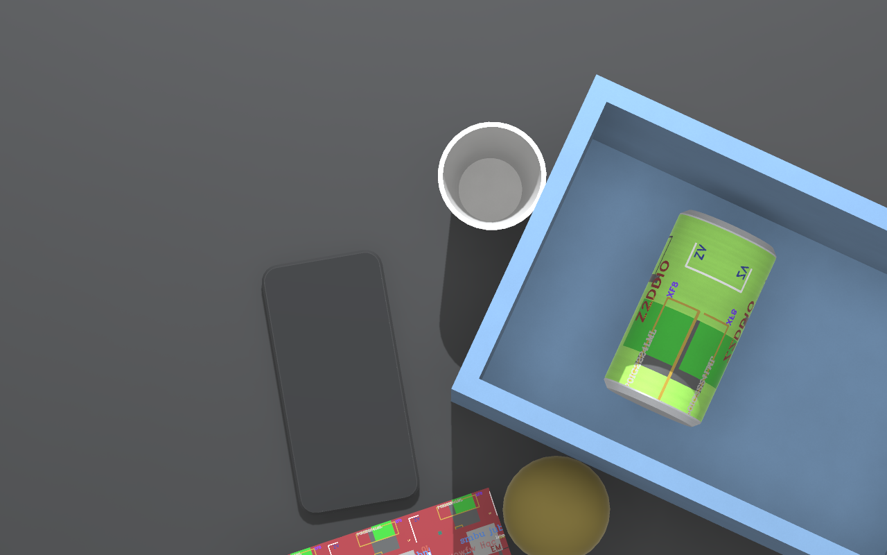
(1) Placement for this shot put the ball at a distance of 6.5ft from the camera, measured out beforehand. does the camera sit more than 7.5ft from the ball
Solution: No.
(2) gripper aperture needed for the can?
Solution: 0.2ft.
